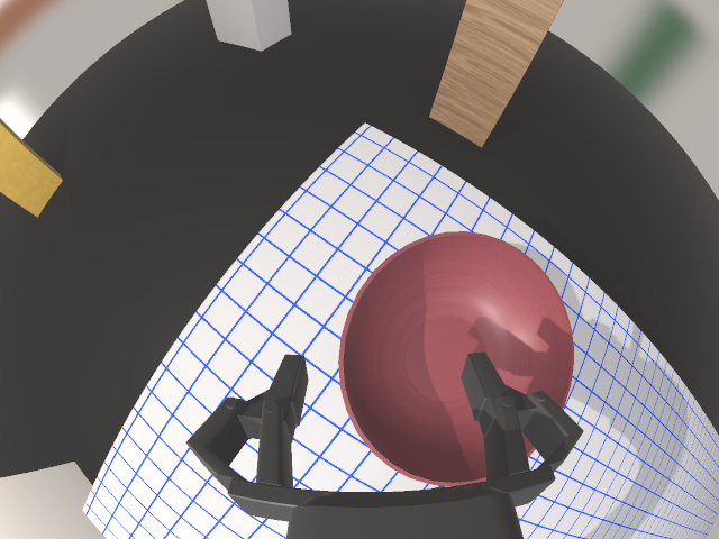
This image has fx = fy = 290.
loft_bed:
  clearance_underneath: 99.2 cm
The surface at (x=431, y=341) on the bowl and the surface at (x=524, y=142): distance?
about 186.8 cm

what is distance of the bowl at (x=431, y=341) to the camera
about 23.9 cm

